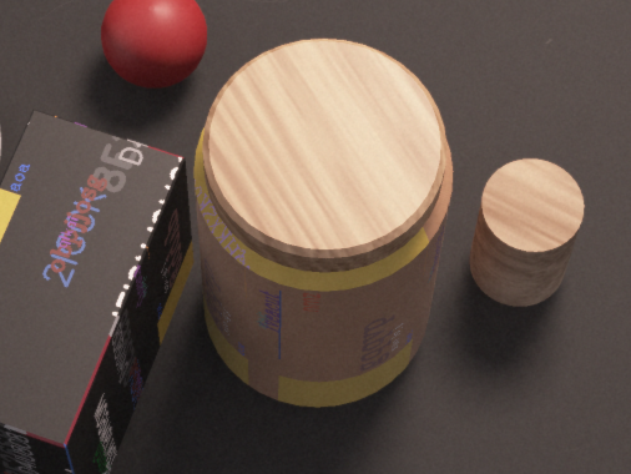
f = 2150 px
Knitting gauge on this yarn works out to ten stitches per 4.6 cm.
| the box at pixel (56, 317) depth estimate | 68.2 cm |
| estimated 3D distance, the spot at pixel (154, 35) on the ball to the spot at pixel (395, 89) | 14.6 cm |
